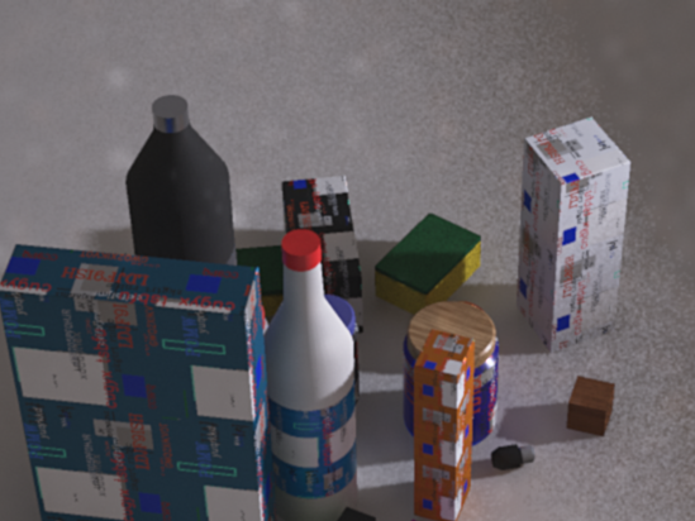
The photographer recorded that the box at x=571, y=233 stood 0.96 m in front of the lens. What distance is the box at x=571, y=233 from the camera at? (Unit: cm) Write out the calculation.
Depth = 96.0 cm (from the question)
No estimate is needed, so the answer is 96.0 cm.
